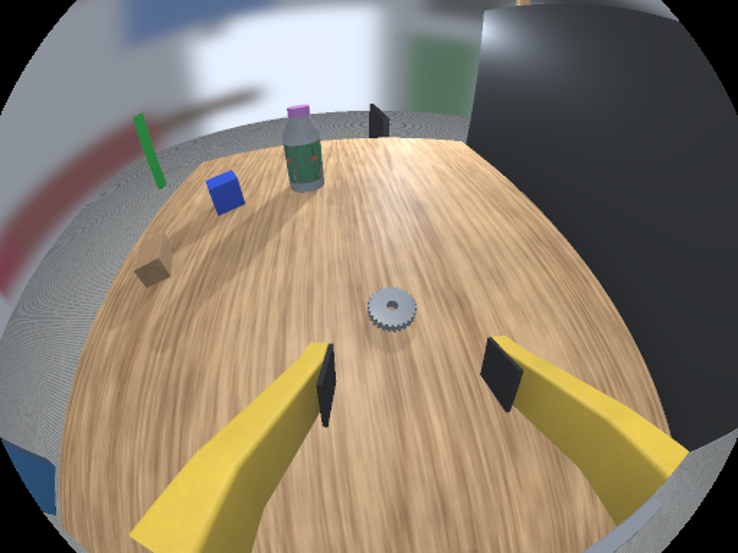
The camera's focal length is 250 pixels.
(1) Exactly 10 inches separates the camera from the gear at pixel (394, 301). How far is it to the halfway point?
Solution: 5 inches
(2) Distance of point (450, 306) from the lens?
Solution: 10.3 inches
